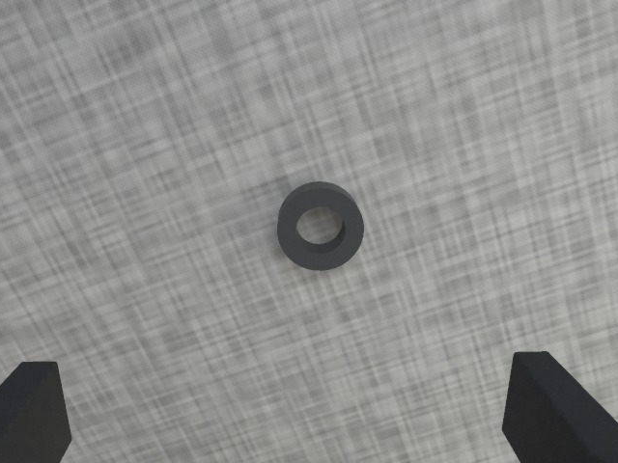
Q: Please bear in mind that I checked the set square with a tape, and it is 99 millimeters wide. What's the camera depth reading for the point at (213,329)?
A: 375 millimeters.
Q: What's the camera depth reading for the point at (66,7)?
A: It's about 304 millimeters away.
